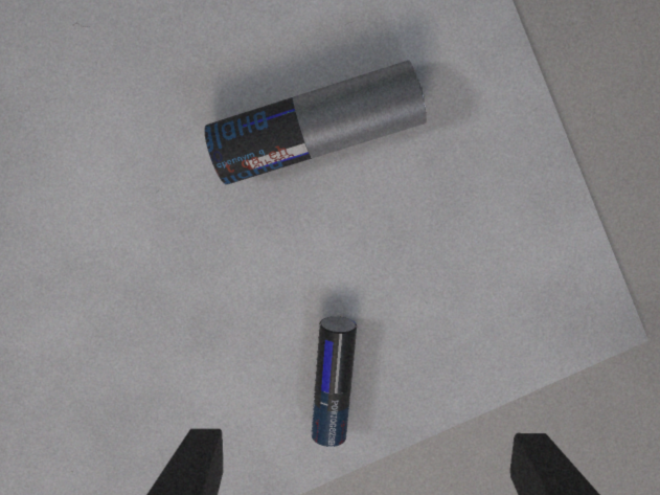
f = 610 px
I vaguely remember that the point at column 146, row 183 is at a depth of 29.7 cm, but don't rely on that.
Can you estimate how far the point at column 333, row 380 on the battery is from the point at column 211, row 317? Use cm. 5.3
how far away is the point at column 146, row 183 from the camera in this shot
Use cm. 21.9
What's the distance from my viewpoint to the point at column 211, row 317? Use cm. 23.6
